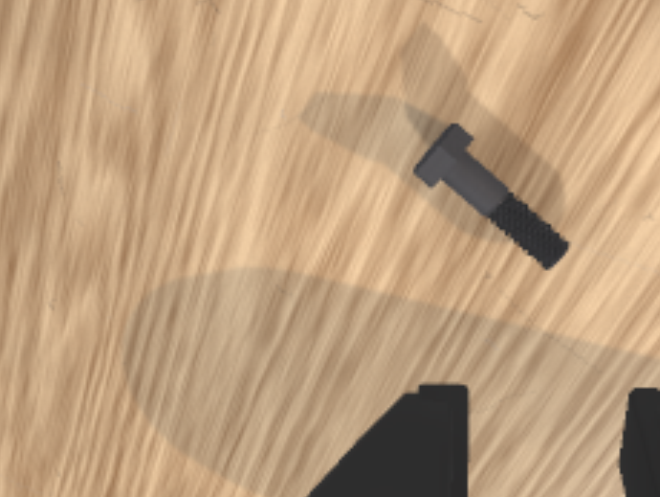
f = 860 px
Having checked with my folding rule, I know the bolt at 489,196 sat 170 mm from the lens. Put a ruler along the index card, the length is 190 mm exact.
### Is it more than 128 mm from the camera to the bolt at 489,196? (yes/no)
Yes

